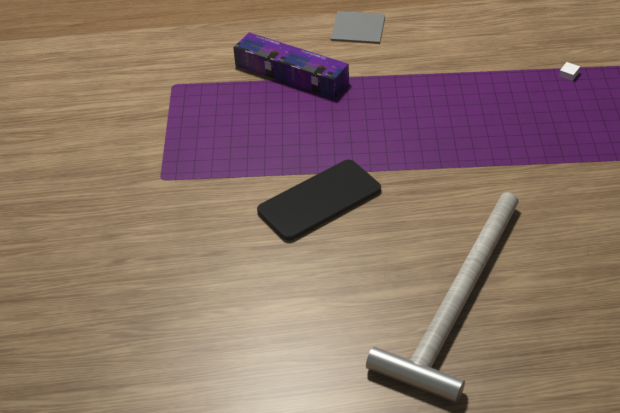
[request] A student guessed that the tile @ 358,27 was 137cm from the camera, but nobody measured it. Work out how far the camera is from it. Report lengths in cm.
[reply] ~167cm.
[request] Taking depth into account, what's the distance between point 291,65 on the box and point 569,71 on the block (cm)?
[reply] ~42cm.
